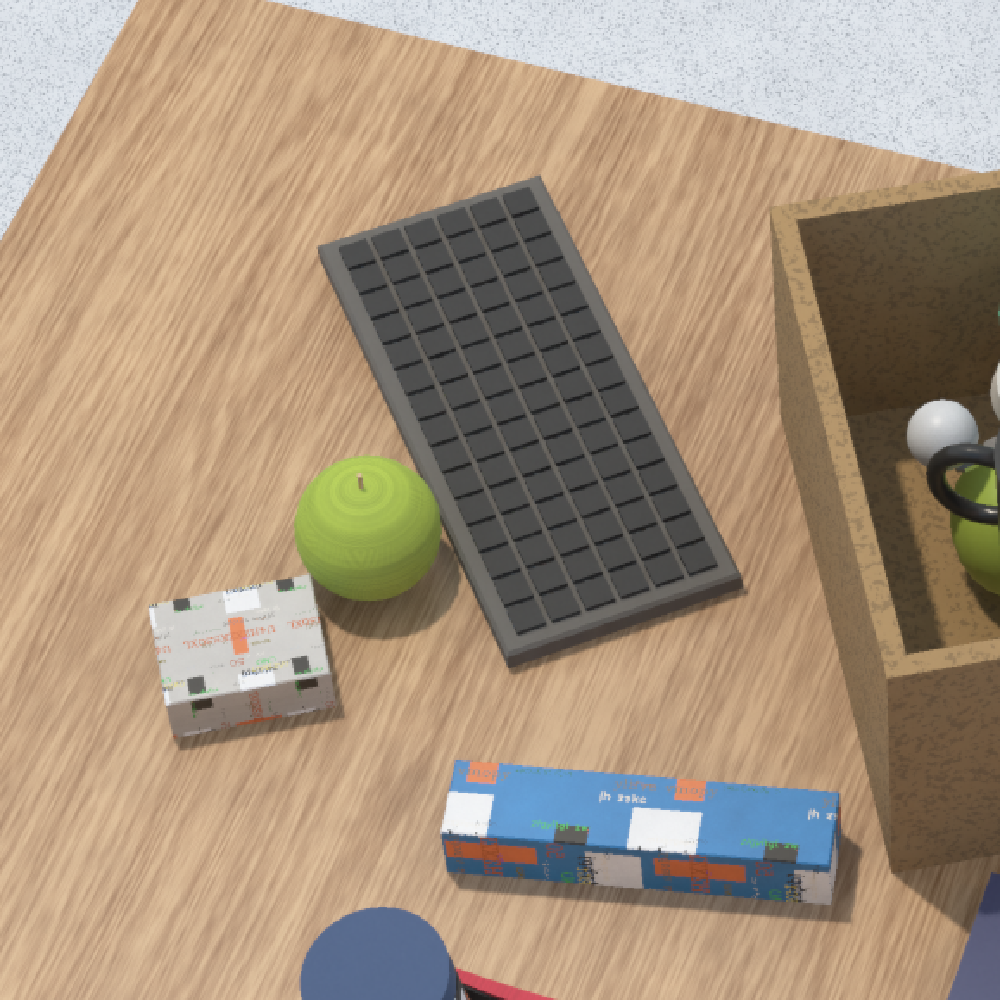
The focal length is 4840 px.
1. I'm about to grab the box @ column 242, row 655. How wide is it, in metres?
Around 0.08 m.
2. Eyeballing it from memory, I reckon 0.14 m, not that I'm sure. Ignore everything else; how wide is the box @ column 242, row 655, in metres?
Around 0.08 m.
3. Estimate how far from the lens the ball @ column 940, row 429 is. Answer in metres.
Around 2.45 m.
